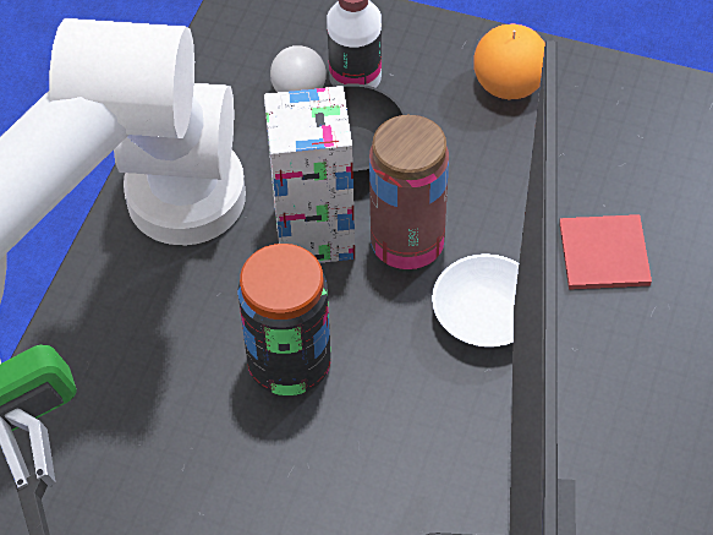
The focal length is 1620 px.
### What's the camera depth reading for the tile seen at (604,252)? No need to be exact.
154 cm.

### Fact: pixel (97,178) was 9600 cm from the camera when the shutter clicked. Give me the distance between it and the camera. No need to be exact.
It looks closer to 276 cm, so I'd double-check that 9600 cm.

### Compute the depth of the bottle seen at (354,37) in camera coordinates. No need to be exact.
160 cm.

